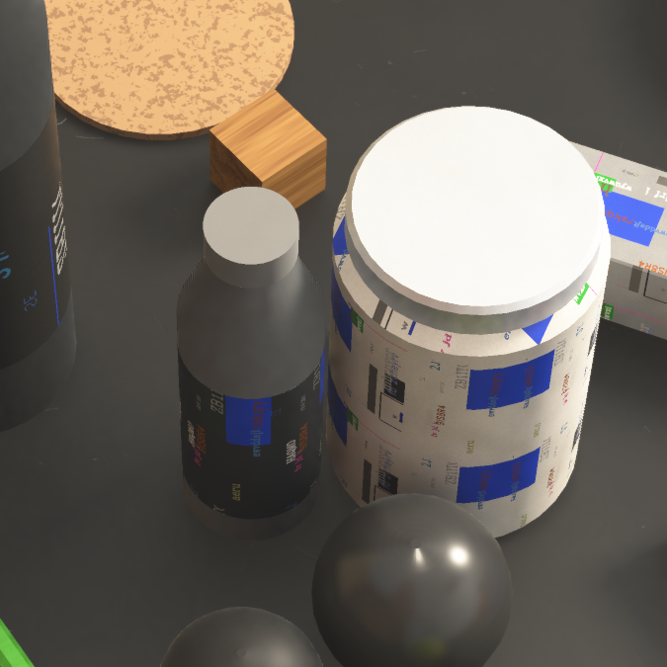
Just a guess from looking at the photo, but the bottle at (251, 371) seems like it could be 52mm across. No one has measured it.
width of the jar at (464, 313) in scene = 87mm
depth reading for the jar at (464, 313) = 928mm
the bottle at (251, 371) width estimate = 48mm
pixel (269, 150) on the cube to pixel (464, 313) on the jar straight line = 195mm
